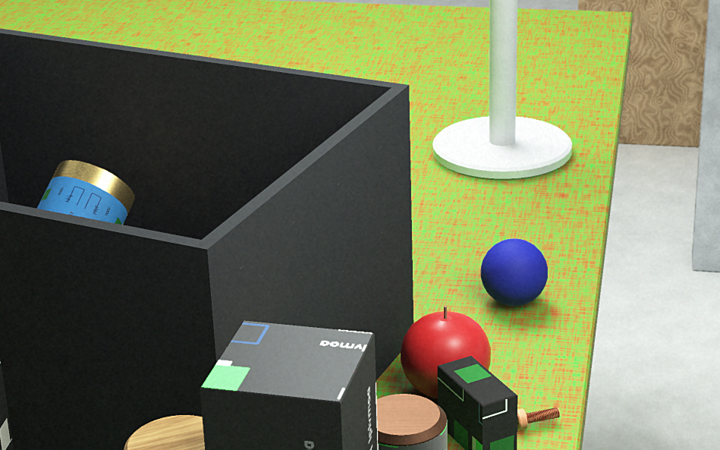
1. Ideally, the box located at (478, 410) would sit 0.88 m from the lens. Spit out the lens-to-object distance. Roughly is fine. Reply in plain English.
Approximately 1.09 m.
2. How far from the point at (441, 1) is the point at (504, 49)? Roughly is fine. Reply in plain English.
Around 2.86 m.
